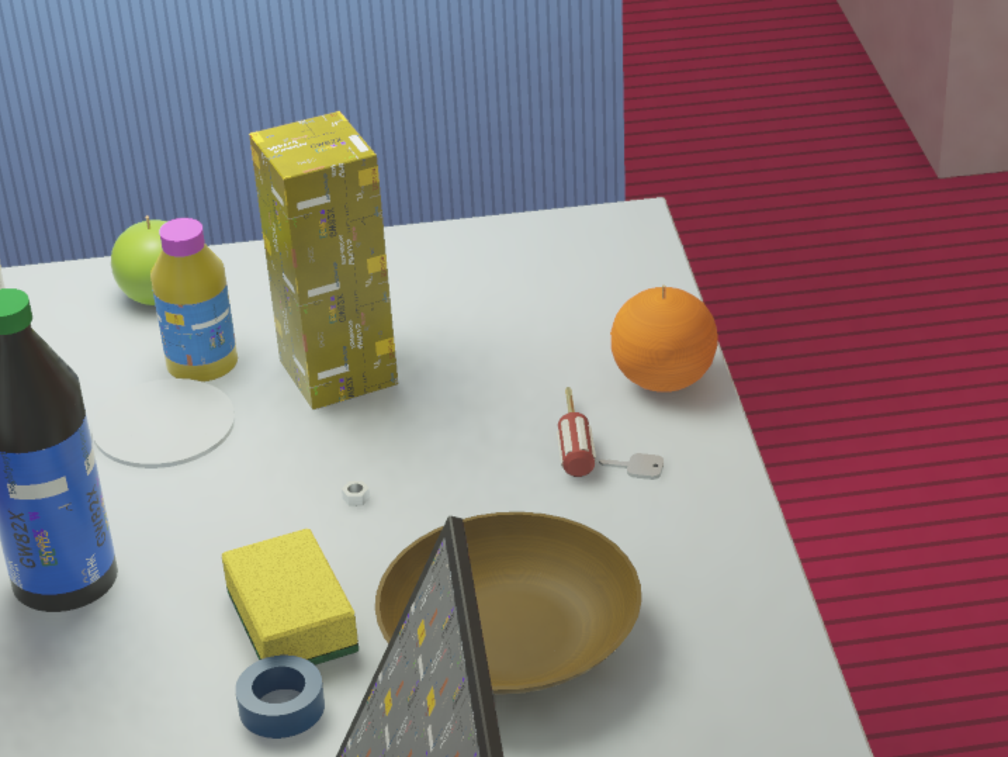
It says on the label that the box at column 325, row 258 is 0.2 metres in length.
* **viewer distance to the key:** 1.5 metres.
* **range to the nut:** 1.5 metres.
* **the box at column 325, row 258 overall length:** 0.2 metres.
